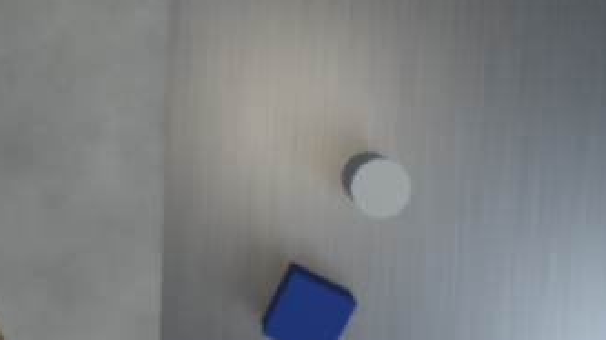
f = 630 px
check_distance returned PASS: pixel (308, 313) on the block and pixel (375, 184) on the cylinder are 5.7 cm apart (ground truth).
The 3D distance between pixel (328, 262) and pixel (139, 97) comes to 10.2 cm.
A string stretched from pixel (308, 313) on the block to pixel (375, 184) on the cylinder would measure 5.7 cm.
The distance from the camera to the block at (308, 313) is 24.7 cm.
